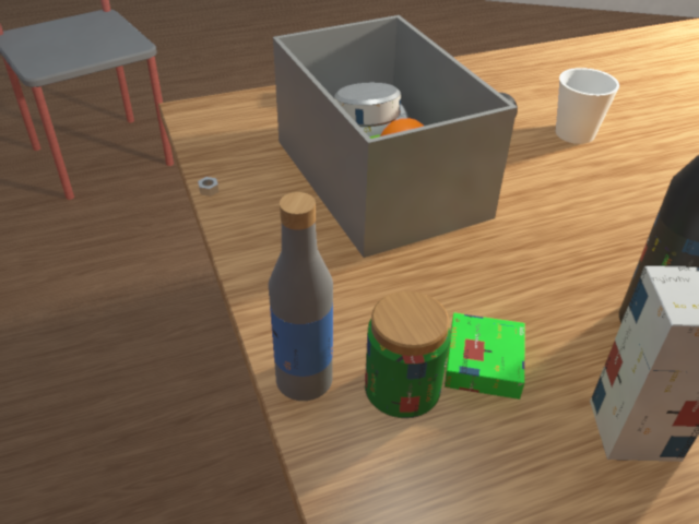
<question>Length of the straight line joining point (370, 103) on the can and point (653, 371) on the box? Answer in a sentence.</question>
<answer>The Euclidean distance from point (370, 103) on the can to point (653, 371) on the box measures 46.6 centimetres.</answer>
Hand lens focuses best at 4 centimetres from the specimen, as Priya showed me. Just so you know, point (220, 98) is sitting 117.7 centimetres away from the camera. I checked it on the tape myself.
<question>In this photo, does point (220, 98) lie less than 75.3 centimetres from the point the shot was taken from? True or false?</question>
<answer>false</answer>
